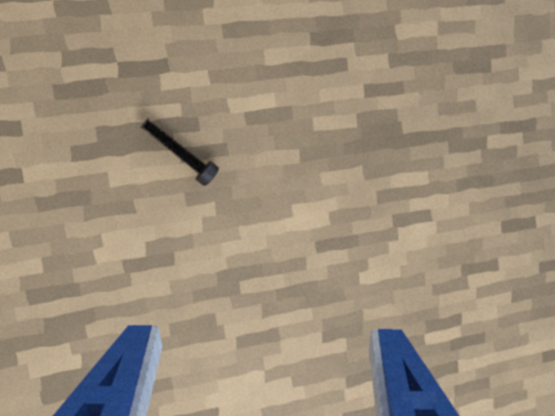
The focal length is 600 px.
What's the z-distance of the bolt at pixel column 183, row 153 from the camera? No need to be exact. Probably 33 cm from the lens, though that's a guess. Its depth is about 36 cm.
